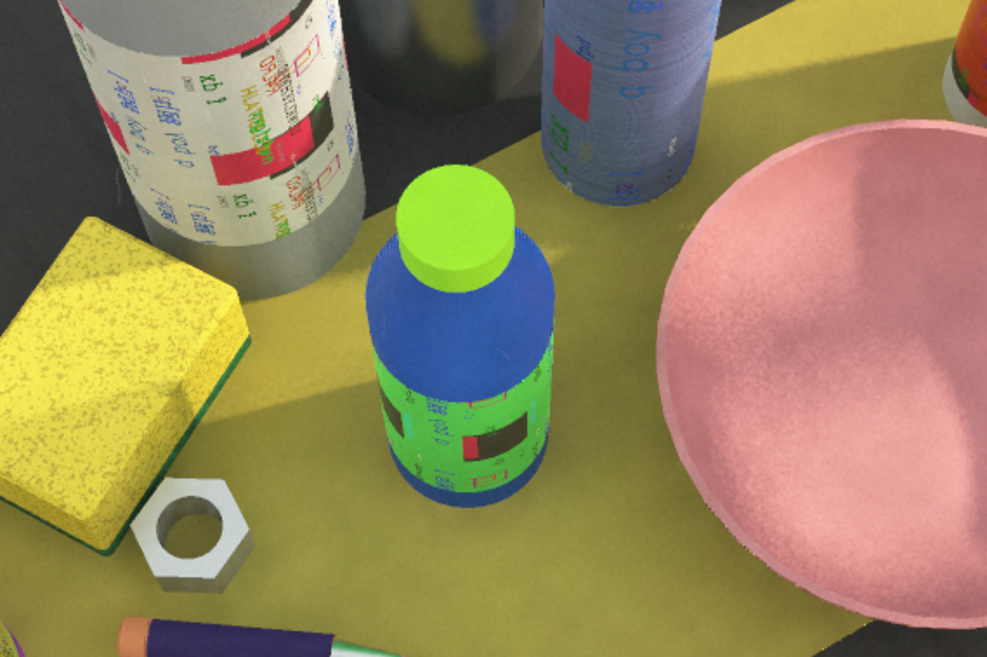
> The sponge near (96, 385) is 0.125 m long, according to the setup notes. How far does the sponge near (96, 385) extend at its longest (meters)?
0.125 m
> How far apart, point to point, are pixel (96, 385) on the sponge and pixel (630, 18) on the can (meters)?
0.266 m
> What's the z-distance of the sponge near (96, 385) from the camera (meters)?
0.806 m
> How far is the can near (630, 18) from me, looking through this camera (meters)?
0.747 m
